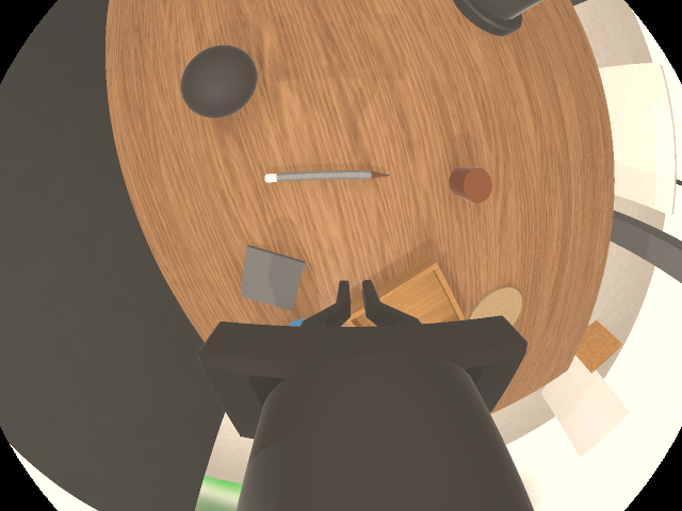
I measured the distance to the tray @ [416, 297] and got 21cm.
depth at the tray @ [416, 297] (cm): 21
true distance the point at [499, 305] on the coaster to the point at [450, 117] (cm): 19.7
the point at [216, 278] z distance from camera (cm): 20.2
